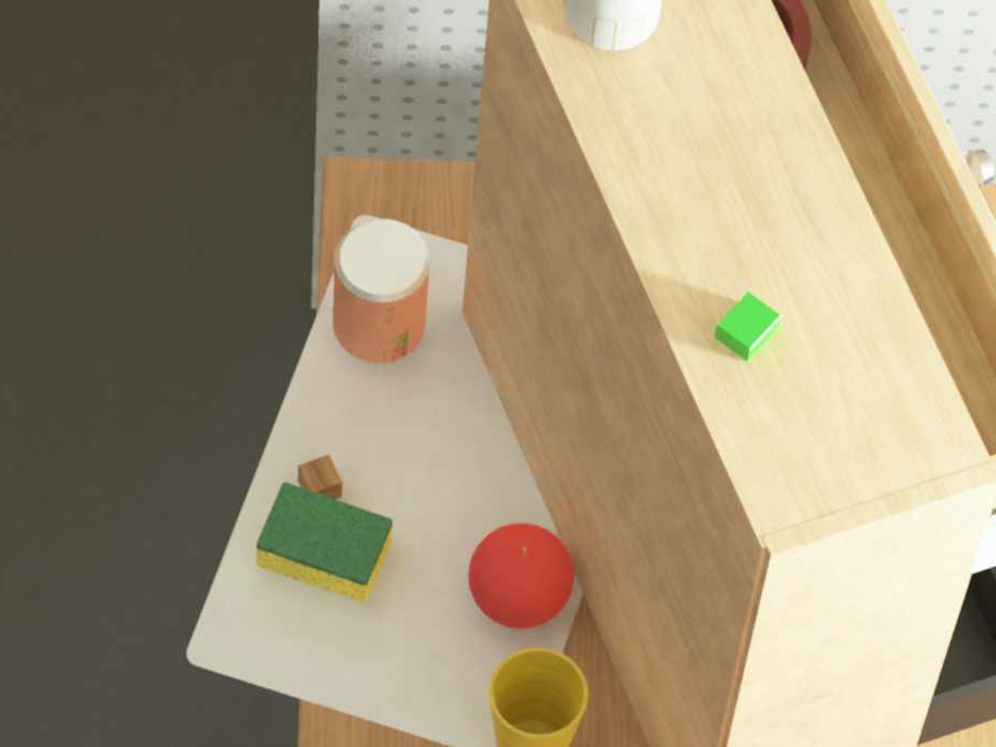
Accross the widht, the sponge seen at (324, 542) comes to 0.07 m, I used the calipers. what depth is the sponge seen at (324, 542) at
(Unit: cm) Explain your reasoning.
True size = 7.0 cm (as stated)
Opposite edges: (309, 583), (338, 501)
Size in the image = sqrt((338 - 309)^2 + (583 - 501)^2) = 87 px
Focal length ≈ 4730 px
Depth = focal length * true size / size in the image = 4730 * 7.0 / 87 = 380.6 cm
